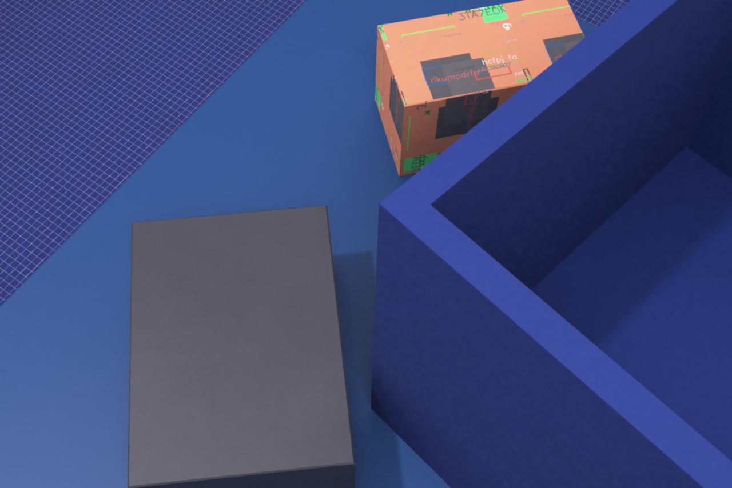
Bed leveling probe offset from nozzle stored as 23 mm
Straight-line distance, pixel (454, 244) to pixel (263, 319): 178 mm.
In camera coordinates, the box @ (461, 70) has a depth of 581 mm.
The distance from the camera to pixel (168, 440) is 467 mm.
